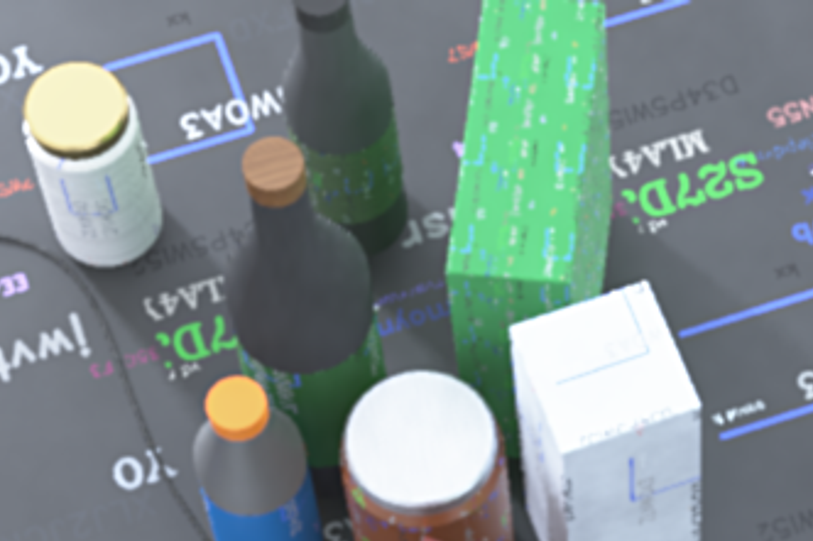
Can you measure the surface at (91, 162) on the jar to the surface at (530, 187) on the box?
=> Around 0.27 metres.
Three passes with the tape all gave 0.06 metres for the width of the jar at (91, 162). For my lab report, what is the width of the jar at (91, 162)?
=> 0.06 metres.
